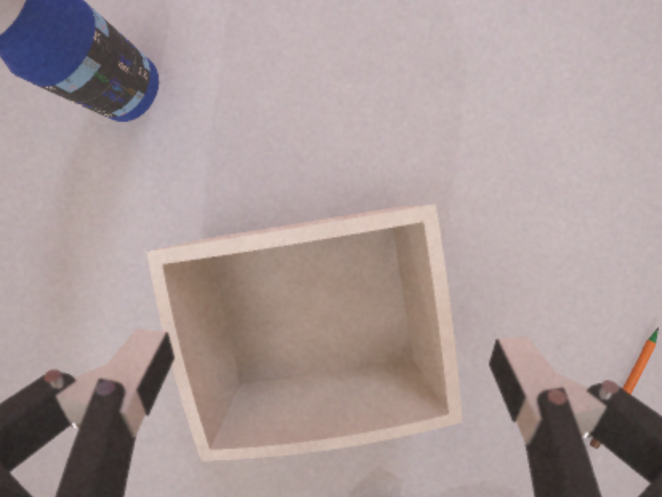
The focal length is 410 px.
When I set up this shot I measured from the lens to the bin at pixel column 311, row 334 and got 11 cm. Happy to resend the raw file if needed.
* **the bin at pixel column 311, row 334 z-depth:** 11 cm.
